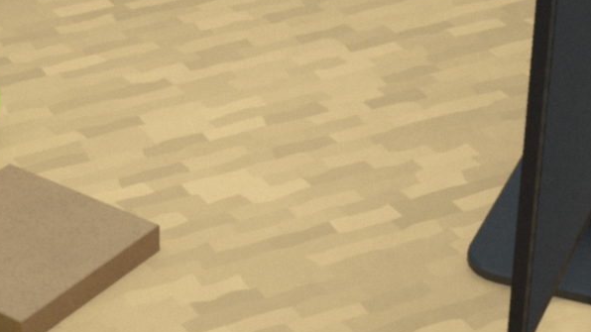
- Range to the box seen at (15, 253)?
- 4 feet
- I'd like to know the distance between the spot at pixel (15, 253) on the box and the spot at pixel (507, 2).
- 1.8 feet
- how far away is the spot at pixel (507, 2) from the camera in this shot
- 5.2 feet
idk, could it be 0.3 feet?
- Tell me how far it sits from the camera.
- 5.2 feet
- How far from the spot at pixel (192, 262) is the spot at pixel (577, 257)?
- 0.8 feet
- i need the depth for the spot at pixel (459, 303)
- 4 feet
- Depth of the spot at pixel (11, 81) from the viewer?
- 4.8 feet
